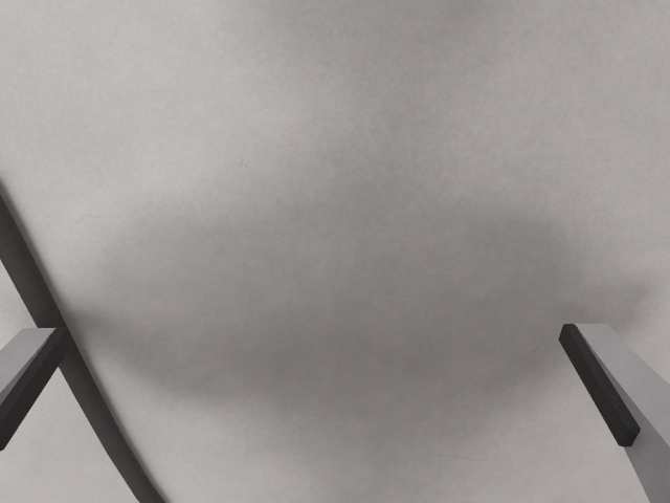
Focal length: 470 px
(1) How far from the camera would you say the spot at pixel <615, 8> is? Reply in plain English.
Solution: 72 mm.
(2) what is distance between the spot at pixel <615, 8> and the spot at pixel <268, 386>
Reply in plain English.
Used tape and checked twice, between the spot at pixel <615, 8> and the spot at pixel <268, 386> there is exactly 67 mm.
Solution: I get 67 mm.
